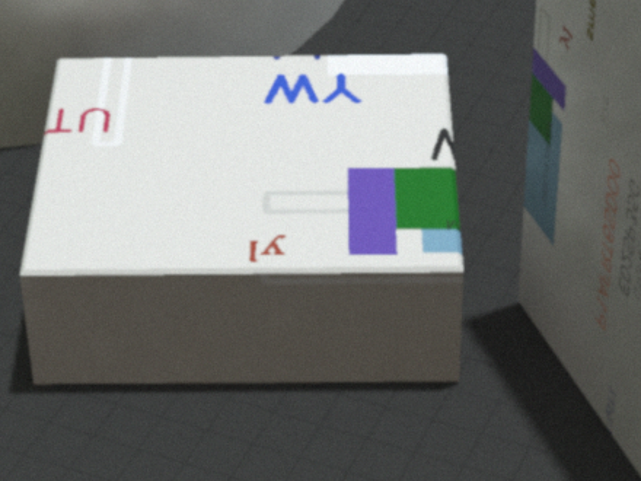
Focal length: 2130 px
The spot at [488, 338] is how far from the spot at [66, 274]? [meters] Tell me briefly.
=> My estimate is 0.088 m.
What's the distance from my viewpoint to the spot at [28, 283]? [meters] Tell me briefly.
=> The spot at [28, 283] sits about 0.404 m away.
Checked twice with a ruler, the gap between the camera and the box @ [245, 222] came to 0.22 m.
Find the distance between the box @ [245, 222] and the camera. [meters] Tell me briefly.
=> Using the given value, 0.22 m.
